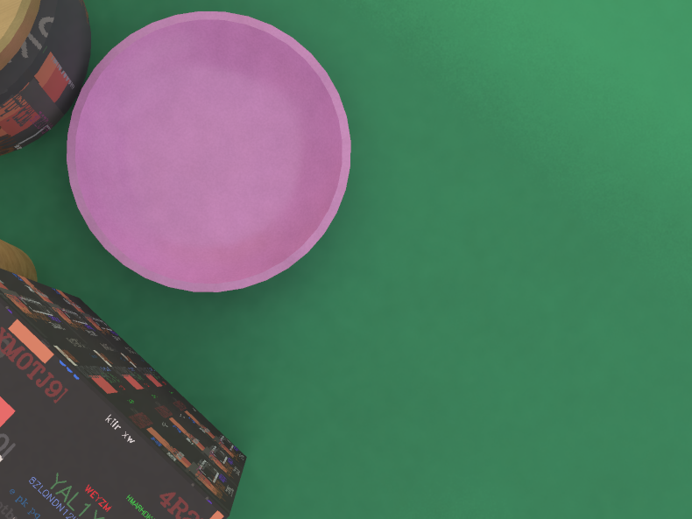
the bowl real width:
99 mm
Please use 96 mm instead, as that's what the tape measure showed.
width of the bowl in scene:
96 mm
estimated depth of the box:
255 mm
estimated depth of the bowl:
432 mm
